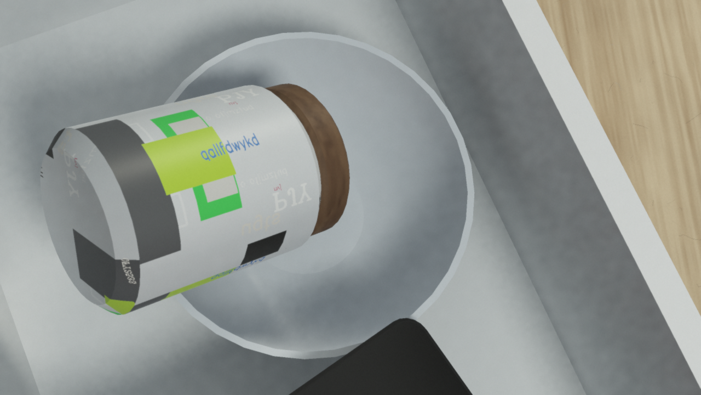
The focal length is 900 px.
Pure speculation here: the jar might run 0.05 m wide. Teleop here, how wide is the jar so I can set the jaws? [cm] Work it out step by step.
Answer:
Depth ≈ 34.2 cm
Opposite edges: (164, 104), (229, 273)
Span in the image = √((229 − 164)² + (273 − 104)²) = 181 px
Real span = depth × span in the image ÷ focal length = 34.2 × 181 ÷ 900 = 6.9 cm
